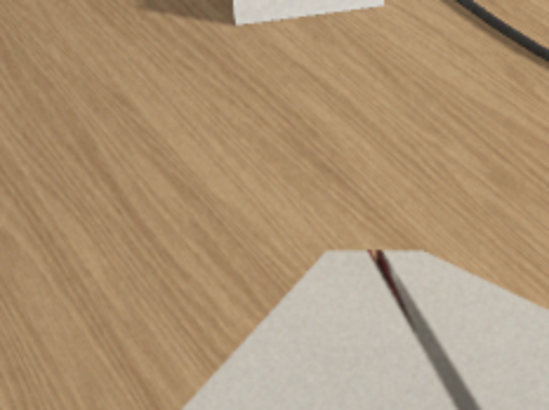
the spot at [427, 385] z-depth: 78mm
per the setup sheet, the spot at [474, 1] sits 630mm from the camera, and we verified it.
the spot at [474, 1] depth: 630mm
